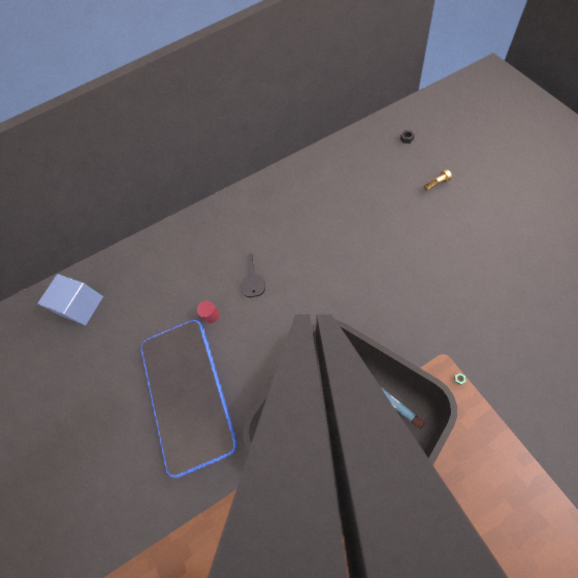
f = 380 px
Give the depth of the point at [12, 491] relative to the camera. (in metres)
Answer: I'd say 0.403 m.
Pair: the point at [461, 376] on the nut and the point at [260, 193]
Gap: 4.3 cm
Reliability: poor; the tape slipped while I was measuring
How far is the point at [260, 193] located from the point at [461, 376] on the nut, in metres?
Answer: The distance is about 0.336 m.
